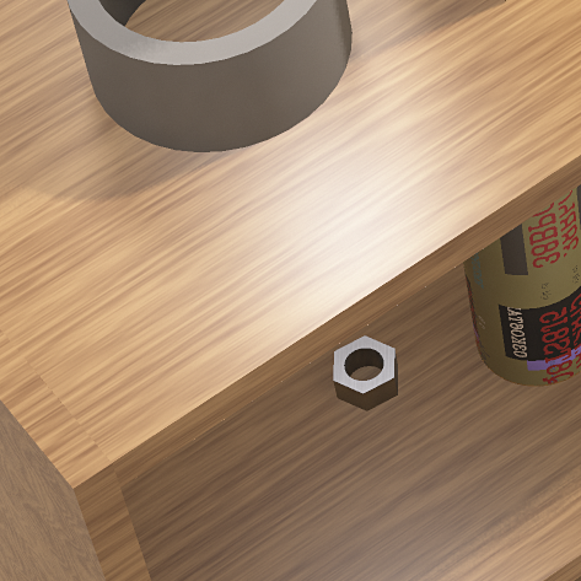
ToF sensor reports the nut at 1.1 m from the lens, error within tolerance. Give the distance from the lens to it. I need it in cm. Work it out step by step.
Depth = 110.0 cm (as stated)
No estimate is needed, so the answer is 110.0 cm.
